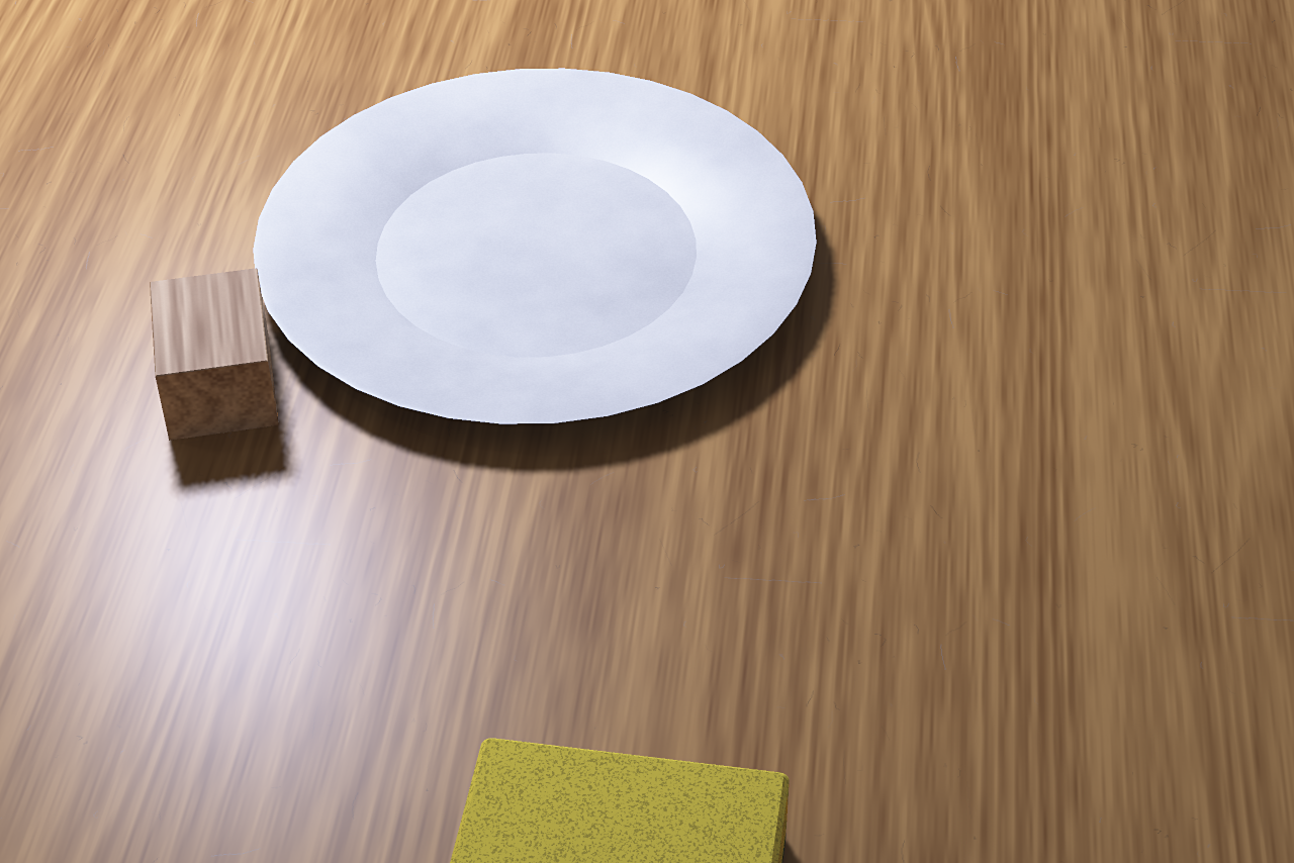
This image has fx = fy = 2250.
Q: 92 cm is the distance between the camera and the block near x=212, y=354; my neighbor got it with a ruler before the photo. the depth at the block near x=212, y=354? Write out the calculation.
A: Distance = 92.0 cm (as stated)
So the depth is 92.0 cm.
